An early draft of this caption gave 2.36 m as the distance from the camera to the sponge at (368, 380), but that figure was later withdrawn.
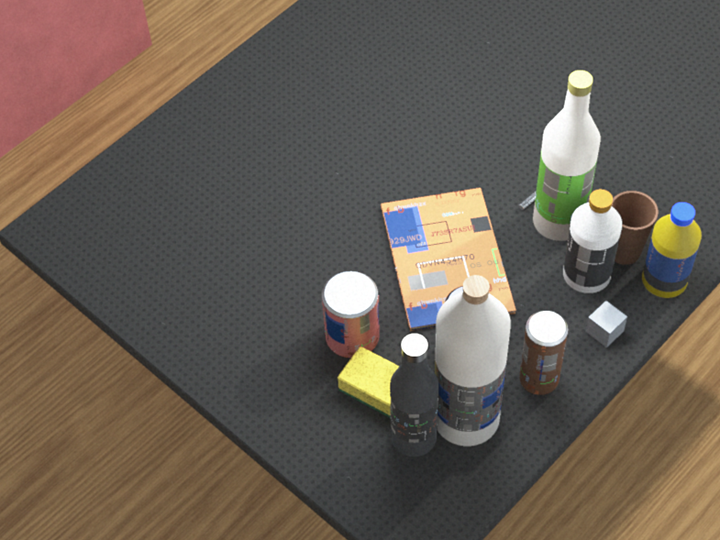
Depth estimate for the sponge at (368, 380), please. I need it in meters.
1.82 m

